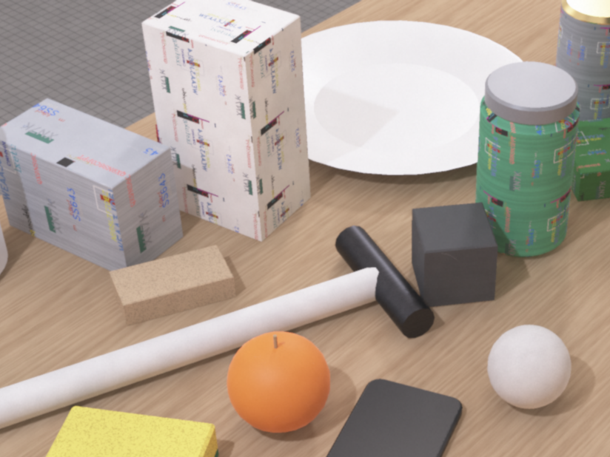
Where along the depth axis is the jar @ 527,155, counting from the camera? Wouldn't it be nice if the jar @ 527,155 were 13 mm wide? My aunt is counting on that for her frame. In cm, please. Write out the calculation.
Physical size ~ 7.2 cm
Edges: (478, 157), (574, 161)
Size in pixels = sqrt((574 - 478)**2 + (161 - 157)**2) = 96 px
Focal length ~ 1270 px
Depth = focal length * physical size / size in pixels = 1270 * 7.2 / 96 = 95.2 cm
